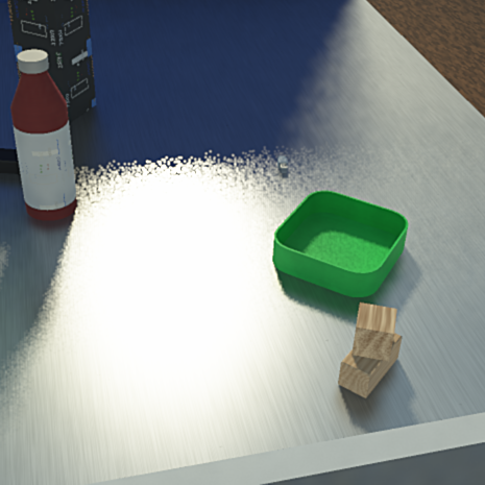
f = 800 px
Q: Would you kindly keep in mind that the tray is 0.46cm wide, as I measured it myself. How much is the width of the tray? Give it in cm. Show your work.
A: 0.46cm can't be right, so I'll go by the picture.
Depth ≈ 86.3 cm
Endpoints: (282, 223), (395, 261)
Size in the image = sqrt((395 - 282)^2 + (261 - 223)^2) = 119 px
True size = depth * size in the image / focal length = 86.3 * 119 / 800 = 12.8 cm
